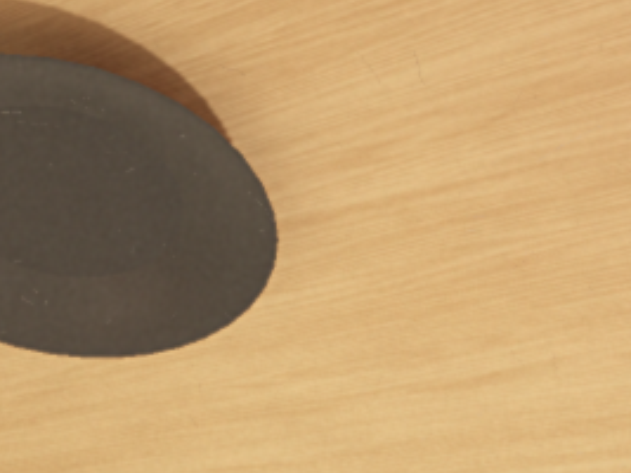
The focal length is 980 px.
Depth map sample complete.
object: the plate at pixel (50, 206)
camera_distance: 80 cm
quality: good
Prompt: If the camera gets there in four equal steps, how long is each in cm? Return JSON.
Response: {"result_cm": 20}

